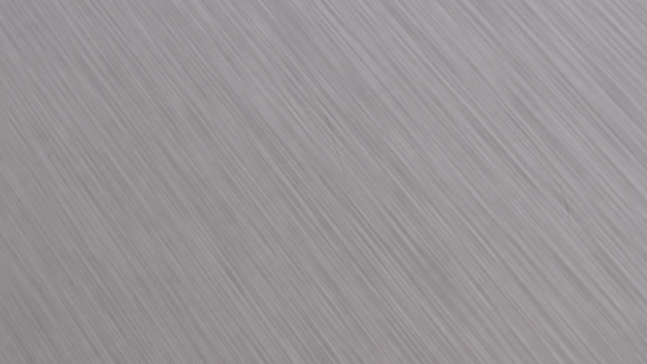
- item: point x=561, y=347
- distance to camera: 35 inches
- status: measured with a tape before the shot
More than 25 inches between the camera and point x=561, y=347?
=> Yes
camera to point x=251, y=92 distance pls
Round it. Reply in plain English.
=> It's 41 inches away.
